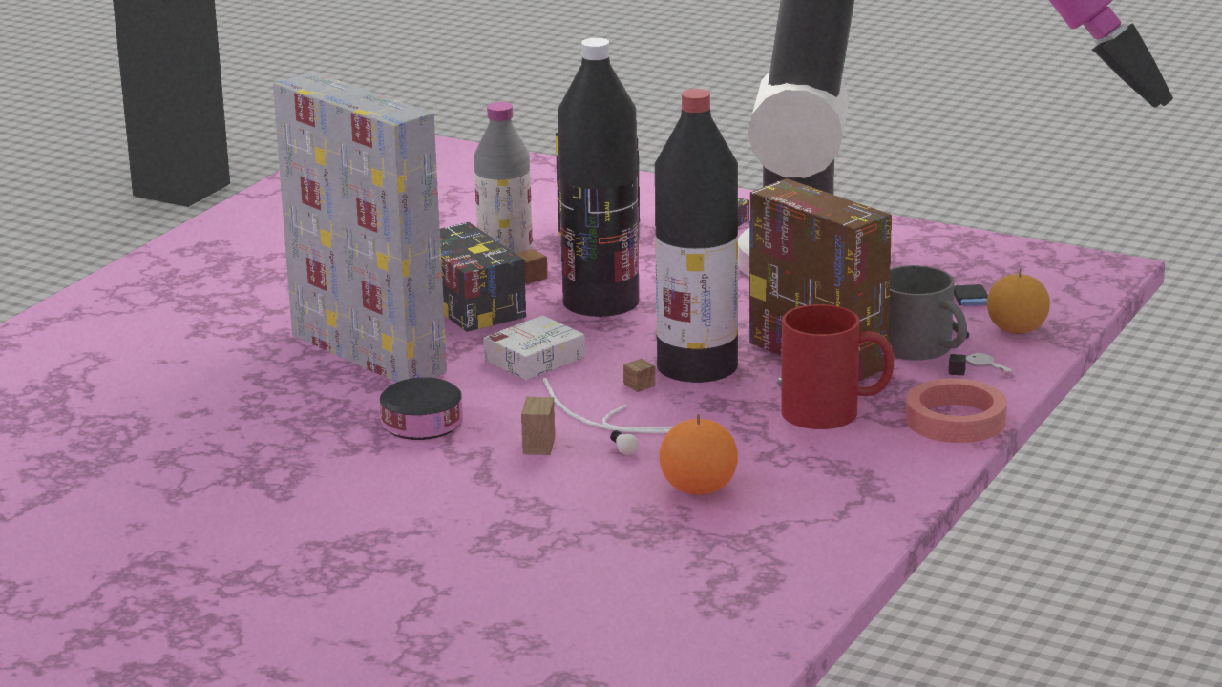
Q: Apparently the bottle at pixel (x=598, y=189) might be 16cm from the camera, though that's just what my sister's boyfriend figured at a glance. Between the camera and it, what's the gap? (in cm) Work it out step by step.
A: Physical size: about 8.6 cm
Edges: (559, 178), (637, 176)
Size in pixels = sqrt((637 - 559)^2 + (178 - 176)^2) = 78 px
Focal length: about 2580 px
Depth = focal length * physical size / size in pixels = 2580 * 8.6 / 78 = 284.5 cm
